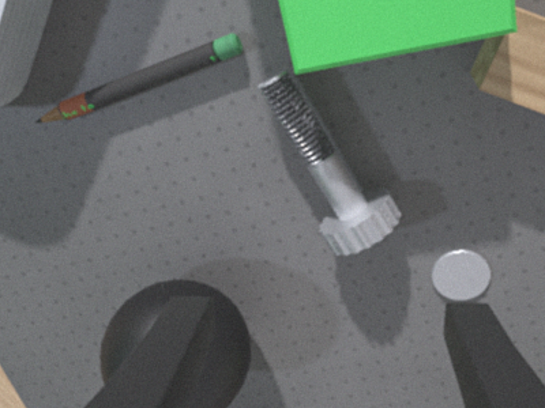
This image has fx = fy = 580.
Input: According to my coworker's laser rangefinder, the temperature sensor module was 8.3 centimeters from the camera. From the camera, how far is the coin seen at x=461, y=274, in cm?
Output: 22.3 centimetres.
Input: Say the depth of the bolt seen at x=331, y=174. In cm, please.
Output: 19.7 centimetres.
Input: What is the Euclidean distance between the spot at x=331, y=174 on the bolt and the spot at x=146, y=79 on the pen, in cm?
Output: 7.3 centimetres.
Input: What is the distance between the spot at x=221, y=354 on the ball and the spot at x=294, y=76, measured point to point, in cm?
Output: 10.2 centimetres.
